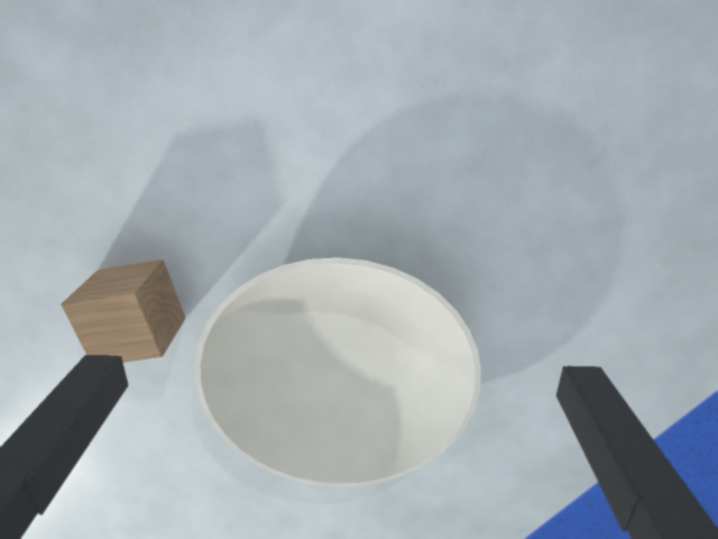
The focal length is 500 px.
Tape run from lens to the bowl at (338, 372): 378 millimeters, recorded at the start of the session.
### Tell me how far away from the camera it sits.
I'll go with the given 378 millimeters.

